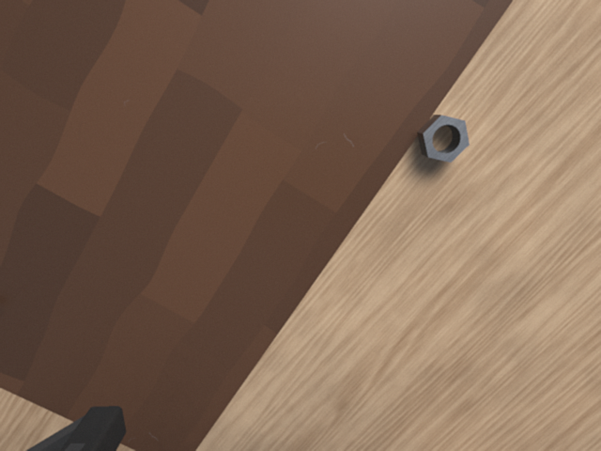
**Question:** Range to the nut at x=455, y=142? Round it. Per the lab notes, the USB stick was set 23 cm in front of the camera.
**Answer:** 18 cm

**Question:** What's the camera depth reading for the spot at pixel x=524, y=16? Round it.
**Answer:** 17 cm

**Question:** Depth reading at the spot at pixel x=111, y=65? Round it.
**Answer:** 18 cm

